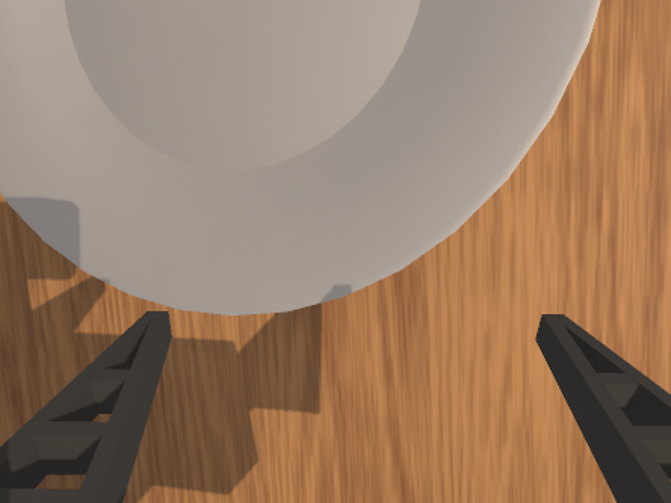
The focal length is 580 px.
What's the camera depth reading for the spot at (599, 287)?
20.7 cm
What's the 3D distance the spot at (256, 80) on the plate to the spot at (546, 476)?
18.5 cm
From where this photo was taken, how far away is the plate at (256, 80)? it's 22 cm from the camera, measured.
22 cm
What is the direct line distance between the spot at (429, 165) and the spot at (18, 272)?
19.7 cm
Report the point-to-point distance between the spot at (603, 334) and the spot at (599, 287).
1.7 cm
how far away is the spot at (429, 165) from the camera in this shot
19.7 cm
